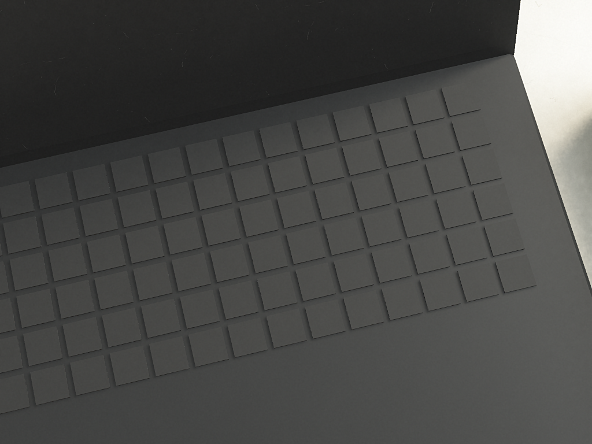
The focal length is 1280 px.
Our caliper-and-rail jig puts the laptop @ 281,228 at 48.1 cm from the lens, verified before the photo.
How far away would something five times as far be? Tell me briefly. It works out to 240.5 cm.
